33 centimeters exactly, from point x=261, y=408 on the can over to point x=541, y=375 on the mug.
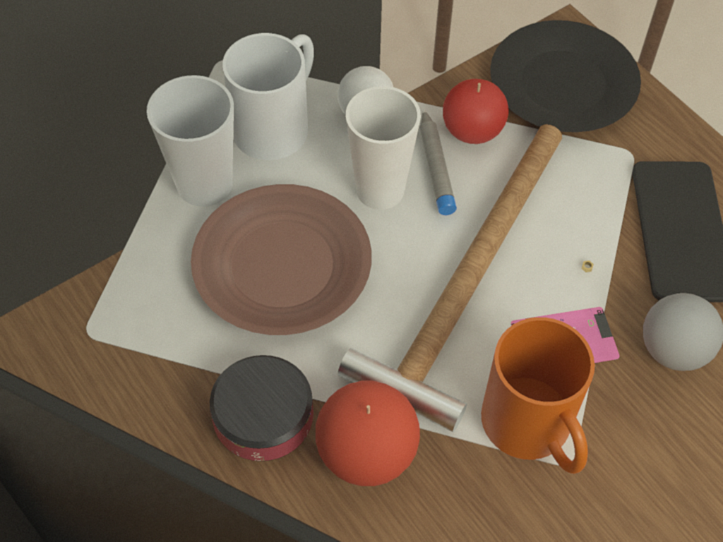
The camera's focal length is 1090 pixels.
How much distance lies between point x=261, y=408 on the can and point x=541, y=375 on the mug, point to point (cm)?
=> 33 centimetres.
